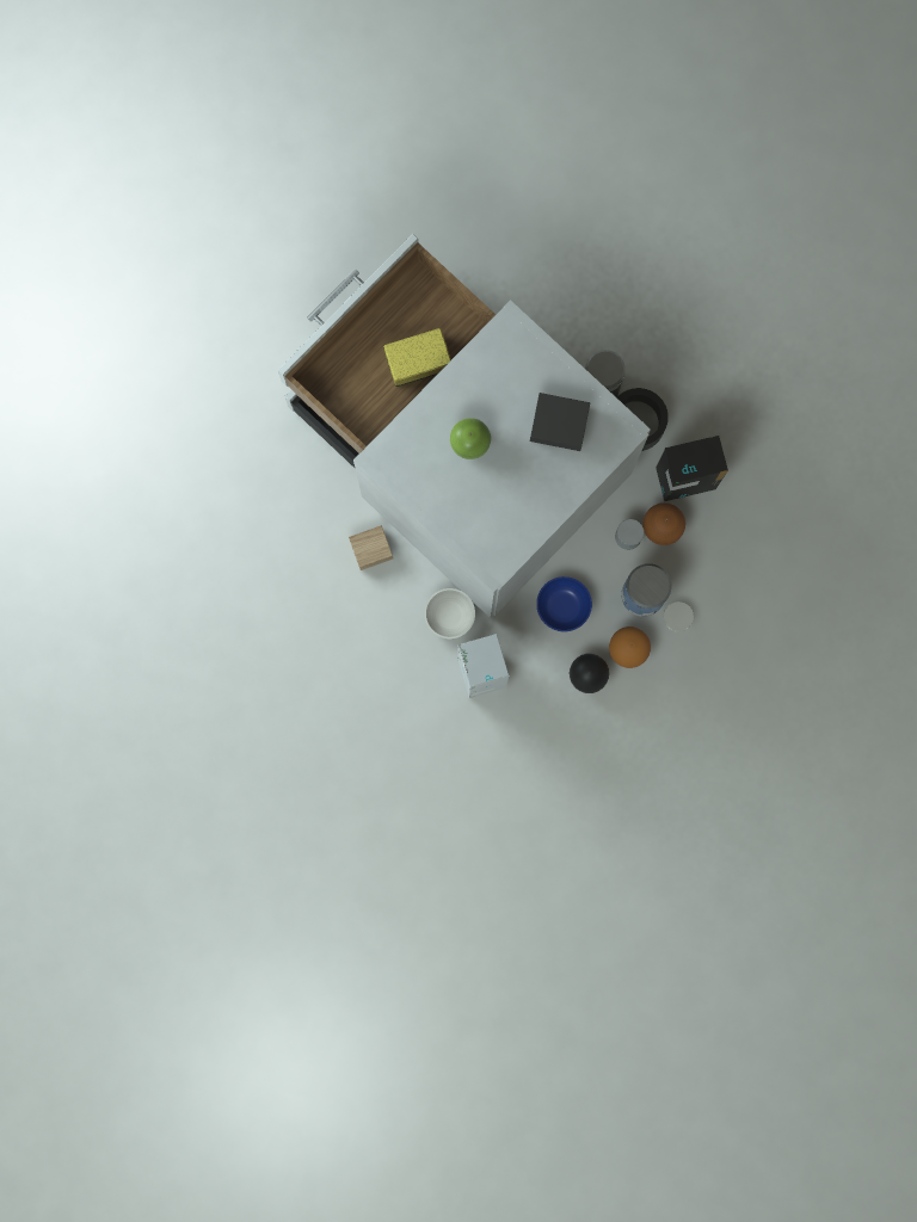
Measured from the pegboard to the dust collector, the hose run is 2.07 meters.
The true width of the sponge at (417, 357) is 0.09 meters.
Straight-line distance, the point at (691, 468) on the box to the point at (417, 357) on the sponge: 0.48 meters.
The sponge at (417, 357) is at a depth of 3.3 meters.
